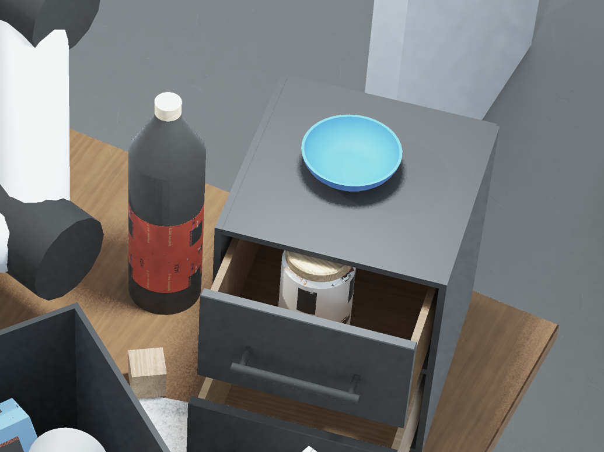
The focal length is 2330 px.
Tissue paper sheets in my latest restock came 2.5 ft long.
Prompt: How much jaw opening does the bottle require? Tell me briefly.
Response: 0.3 ft

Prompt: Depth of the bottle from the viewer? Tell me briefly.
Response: Maybe 8.7 ft.

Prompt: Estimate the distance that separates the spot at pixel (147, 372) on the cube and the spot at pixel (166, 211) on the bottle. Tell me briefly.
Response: About 0.6 ft, straight-line.

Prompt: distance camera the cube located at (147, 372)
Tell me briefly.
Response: About 8.8 ft.

